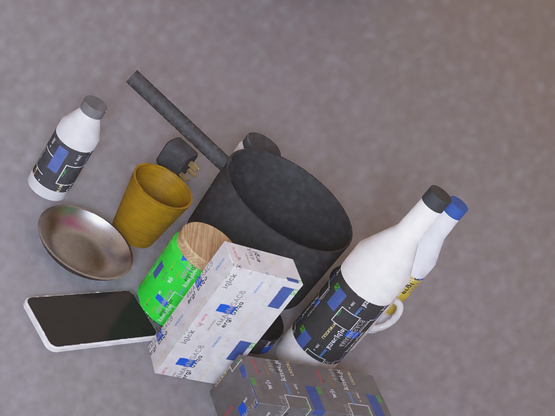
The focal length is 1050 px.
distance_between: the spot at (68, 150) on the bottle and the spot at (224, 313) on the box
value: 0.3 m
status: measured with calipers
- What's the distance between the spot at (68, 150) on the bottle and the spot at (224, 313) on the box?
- 0.3 m
